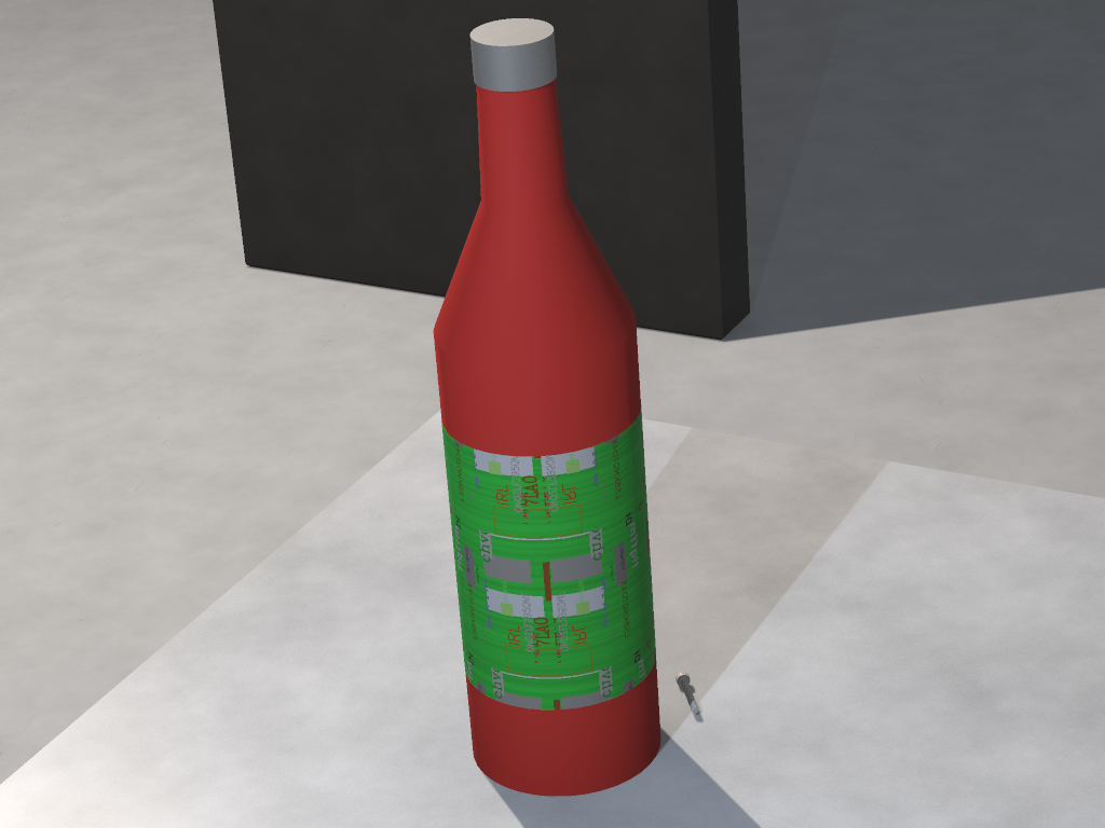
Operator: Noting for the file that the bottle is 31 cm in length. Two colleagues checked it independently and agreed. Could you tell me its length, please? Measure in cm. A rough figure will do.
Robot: 31
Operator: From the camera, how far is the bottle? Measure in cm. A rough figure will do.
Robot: 108
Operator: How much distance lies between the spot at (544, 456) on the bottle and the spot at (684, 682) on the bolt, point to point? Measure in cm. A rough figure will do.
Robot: 17
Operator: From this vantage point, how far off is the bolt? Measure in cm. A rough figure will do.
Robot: 121
